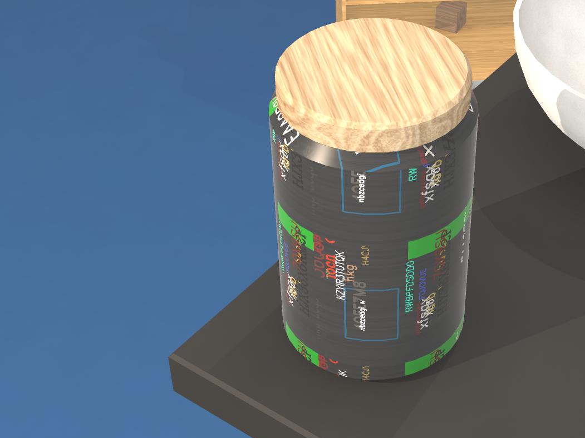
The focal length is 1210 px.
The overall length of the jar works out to 6.4 in.
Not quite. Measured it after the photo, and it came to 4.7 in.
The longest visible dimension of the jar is 4.7 in.
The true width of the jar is 2.4 in.
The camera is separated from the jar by 14 in.
